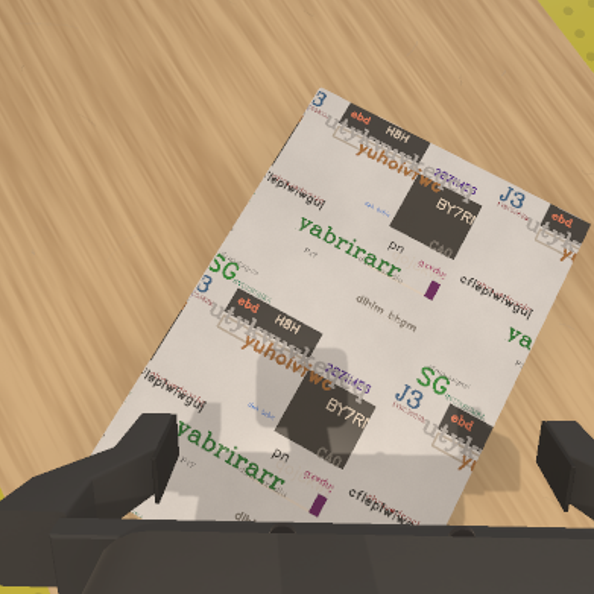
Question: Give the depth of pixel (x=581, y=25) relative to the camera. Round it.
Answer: 14 in

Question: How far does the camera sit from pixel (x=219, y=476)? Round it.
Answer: 11 in

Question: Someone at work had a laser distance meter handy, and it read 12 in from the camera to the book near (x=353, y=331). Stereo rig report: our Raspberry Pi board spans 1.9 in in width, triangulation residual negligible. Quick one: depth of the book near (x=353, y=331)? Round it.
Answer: 12 in

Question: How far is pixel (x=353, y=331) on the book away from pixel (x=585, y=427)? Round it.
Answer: 5 in

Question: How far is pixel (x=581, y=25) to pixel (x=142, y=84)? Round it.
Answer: 10 in

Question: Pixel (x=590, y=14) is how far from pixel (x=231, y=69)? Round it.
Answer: 8 in

